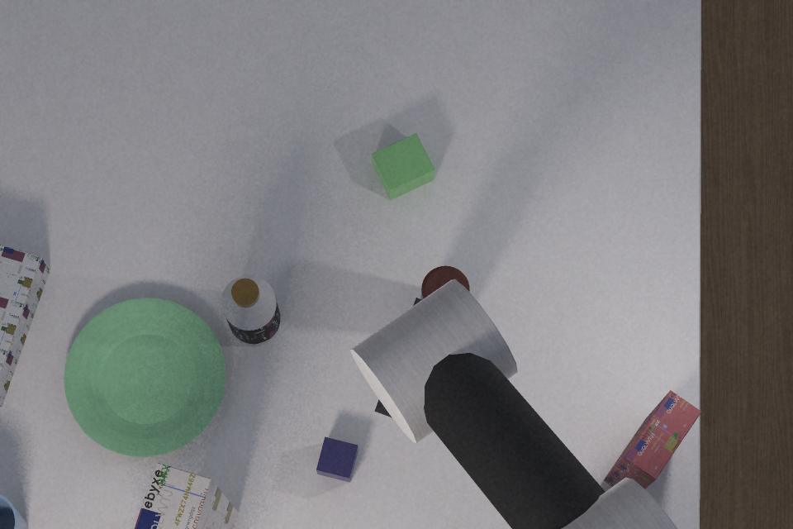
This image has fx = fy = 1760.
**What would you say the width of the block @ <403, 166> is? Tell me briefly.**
Approximately 0.06 meters.

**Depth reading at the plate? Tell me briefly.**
Estimated at 2.04 meters.

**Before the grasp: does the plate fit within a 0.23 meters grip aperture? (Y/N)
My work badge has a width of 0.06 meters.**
Y.

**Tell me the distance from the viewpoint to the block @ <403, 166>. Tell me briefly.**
Roughly 2.06 meters.

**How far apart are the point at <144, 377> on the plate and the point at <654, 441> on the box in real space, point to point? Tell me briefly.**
Around 0.6 meters, point to point.

